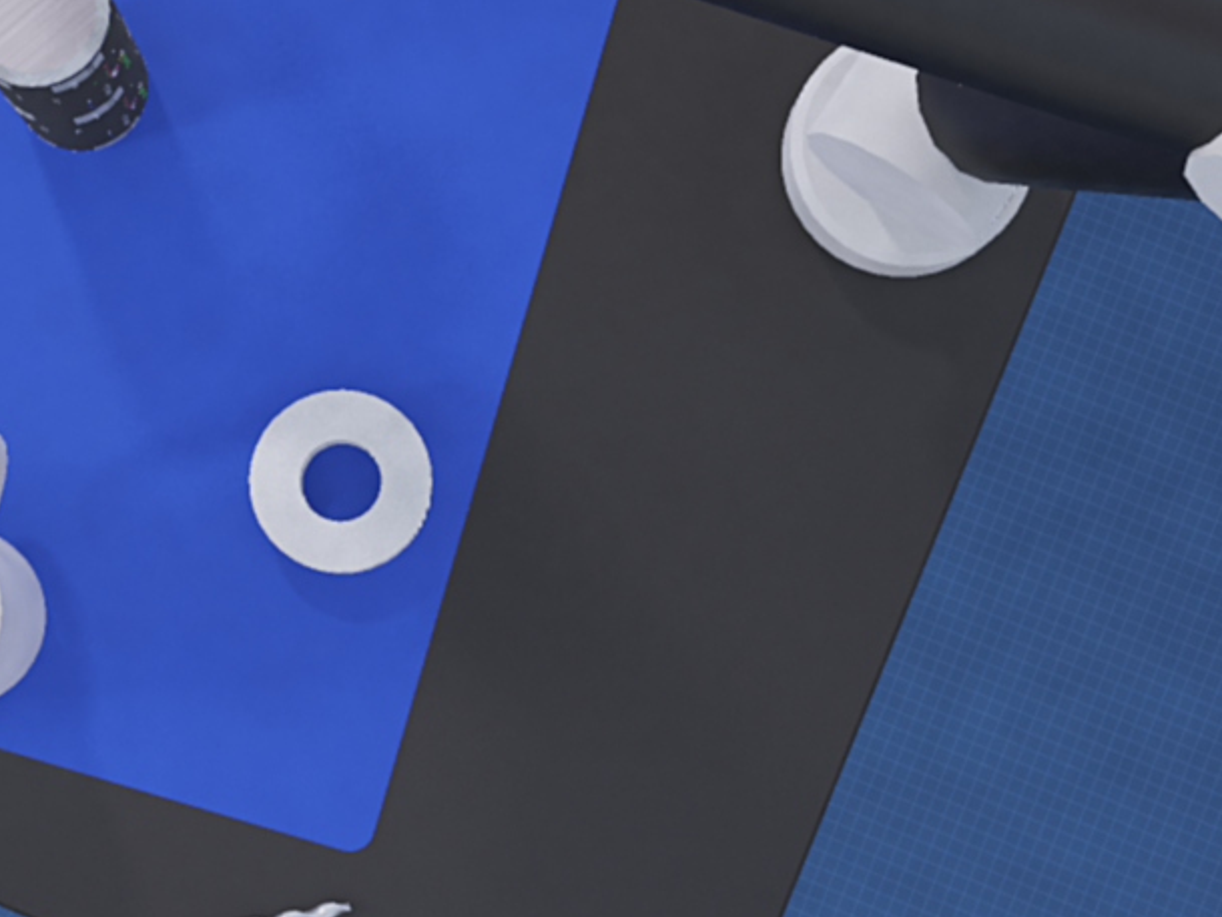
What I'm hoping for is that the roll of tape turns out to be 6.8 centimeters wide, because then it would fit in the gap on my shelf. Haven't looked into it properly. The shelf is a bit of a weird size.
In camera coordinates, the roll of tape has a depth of 107.7 centimeters.
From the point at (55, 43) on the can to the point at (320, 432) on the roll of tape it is 19.2 centimeters.
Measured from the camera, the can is 97.4 centimeters away.
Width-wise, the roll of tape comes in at 6.9 centimeters.
